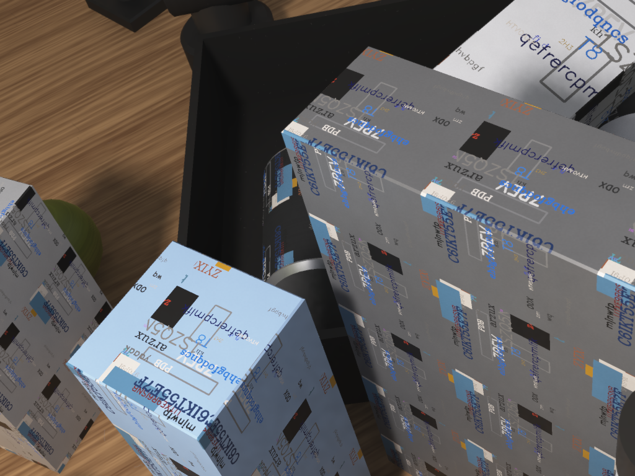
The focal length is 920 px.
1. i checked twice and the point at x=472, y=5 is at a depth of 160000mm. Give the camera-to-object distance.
About 700mm, going by the photo. Is 160000mm a typo?
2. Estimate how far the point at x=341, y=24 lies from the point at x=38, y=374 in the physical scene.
That's roughly 349mm.
